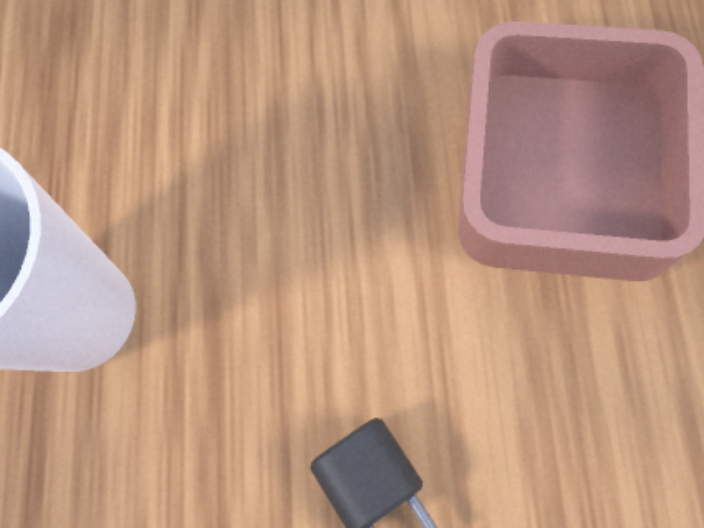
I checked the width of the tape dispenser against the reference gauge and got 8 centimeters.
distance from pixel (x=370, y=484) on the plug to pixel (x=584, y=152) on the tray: 16 centimeters
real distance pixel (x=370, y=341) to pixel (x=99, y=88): 18 centimeters
